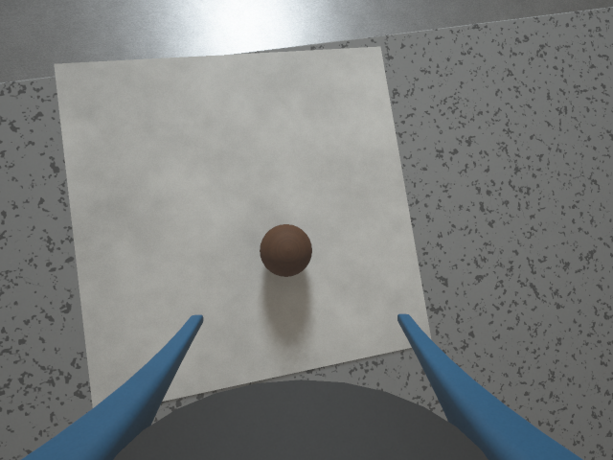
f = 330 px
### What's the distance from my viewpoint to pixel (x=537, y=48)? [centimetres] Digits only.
32

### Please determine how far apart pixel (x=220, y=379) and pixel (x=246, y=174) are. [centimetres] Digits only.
16

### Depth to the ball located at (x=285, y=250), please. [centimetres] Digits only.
23

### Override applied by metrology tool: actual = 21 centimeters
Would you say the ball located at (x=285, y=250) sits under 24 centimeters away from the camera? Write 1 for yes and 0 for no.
1

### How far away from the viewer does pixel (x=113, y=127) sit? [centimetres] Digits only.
23

